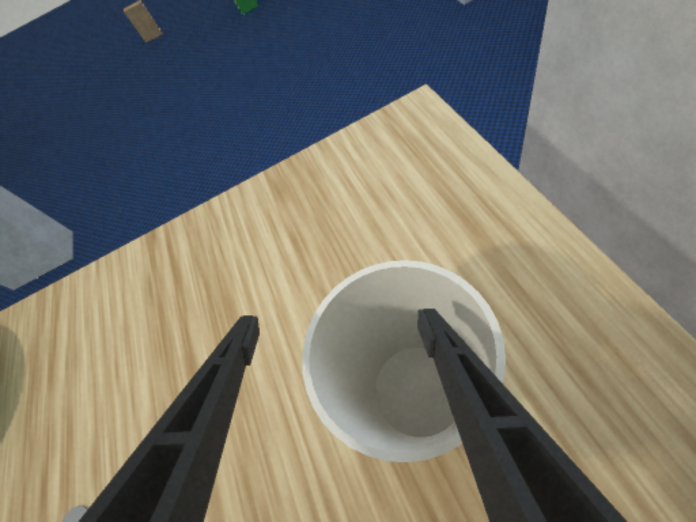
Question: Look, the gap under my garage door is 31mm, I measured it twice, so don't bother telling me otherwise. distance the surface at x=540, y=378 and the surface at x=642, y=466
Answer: 53mm.

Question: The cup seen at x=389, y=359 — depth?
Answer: 224mm.

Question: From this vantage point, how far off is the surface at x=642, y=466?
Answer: 174mm.

